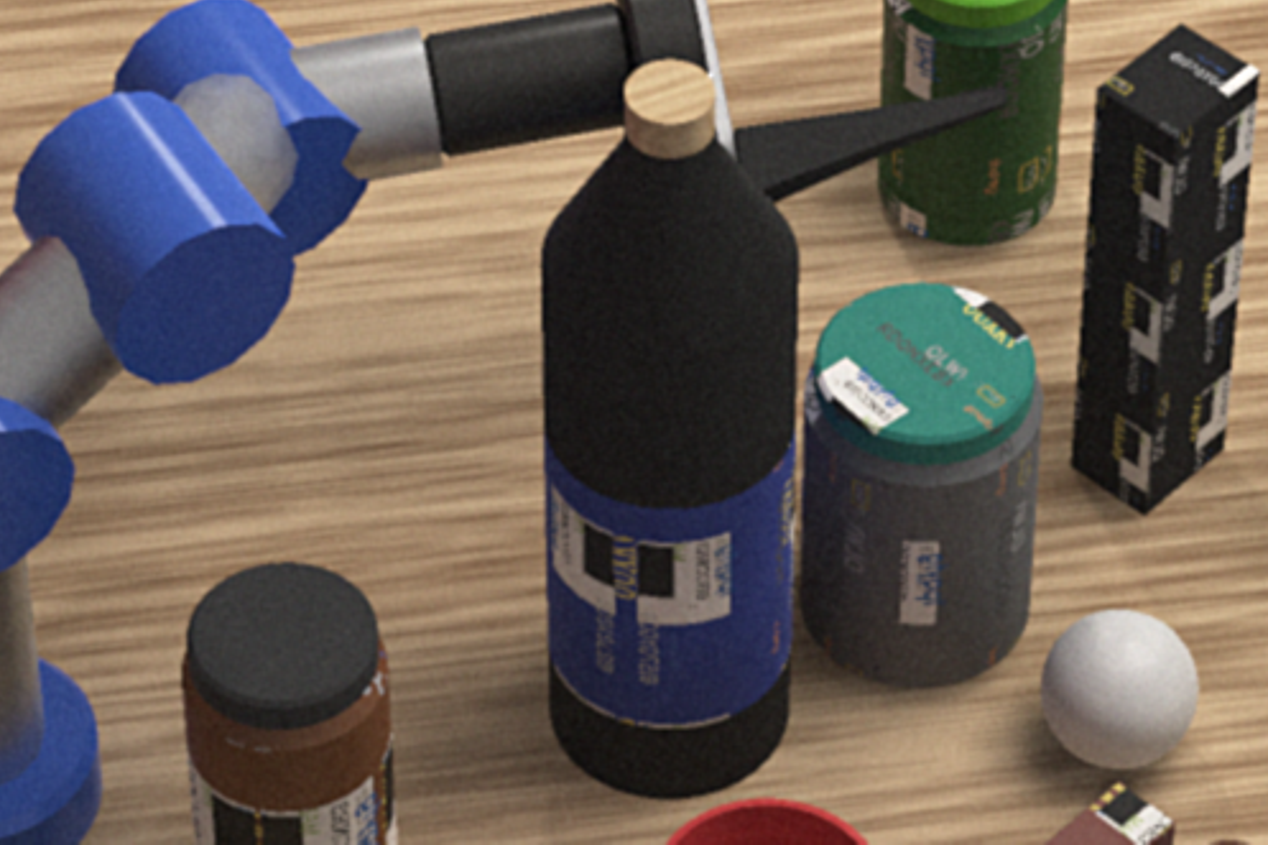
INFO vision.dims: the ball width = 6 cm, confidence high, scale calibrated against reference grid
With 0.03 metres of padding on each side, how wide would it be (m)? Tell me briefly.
That comes to 0.12 metres.
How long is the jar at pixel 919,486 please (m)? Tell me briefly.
0.16 metres.
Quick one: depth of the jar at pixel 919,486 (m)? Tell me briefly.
The depth is 2.23 metres.
